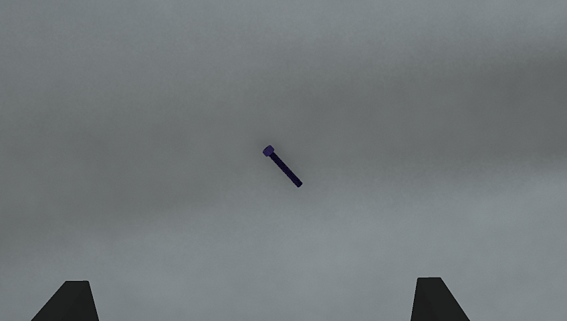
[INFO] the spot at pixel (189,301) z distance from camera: 24.4 centimeters
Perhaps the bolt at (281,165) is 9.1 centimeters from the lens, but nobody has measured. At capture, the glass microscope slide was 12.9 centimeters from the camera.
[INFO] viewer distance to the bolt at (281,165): 20.7 centimeters
